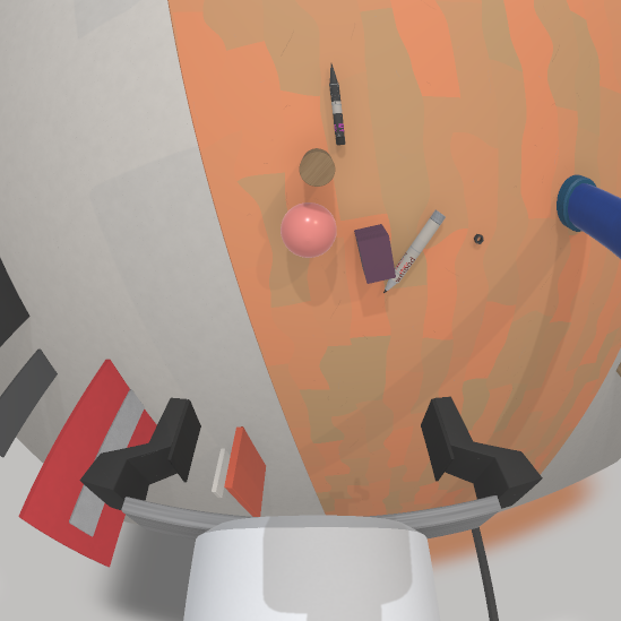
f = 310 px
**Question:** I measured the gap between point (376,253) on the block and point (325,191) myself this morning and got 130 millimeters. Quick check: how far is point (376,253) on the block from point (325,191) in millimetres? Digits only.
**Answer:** 130

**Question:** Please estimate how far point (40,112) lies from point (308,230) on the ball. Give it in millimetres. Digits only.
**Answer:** 2028

